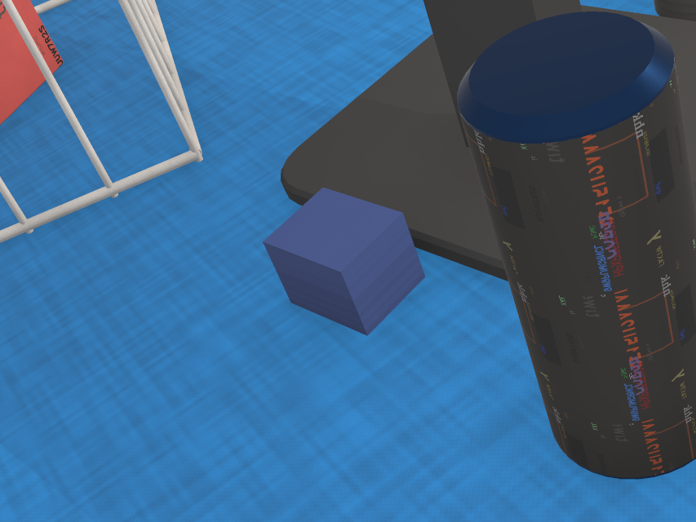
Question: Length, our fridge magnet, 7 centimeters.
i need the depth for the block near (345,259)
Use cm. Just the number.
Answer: 39.9

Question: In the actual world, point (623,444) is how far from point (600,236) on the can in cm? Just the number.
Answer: 7.9

